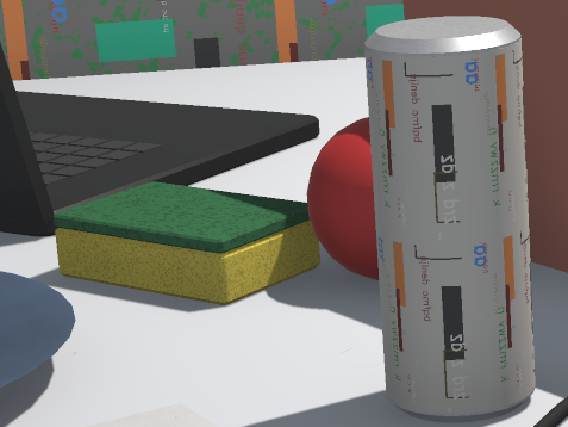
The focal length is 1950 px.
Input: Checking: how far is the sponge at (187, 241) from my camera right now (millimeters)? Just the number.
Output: 824
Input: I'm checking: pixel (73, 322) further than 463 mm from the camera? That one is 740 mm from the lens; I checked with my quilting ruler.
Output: Yes.
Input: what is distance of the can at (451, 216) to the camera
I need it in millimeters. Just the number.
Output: 635
